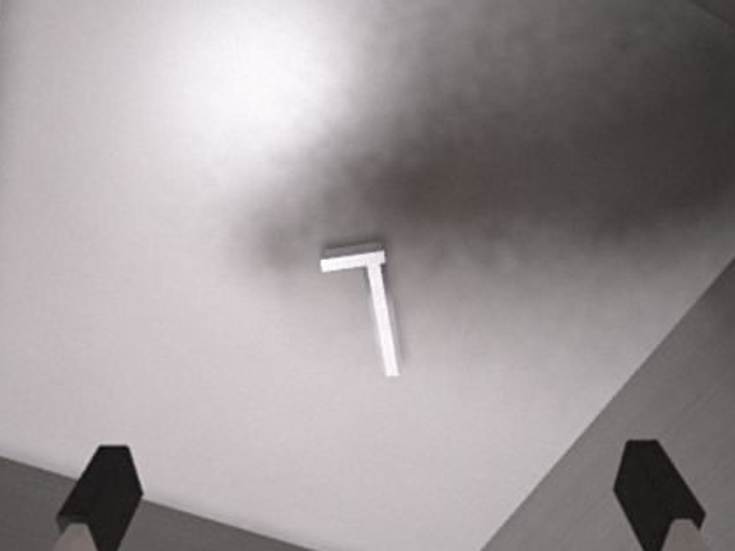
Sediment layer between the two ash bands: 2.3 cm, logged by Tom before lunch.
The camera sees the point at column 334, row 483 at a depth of 21 cm.
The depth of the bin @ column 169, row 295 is 18 cm.
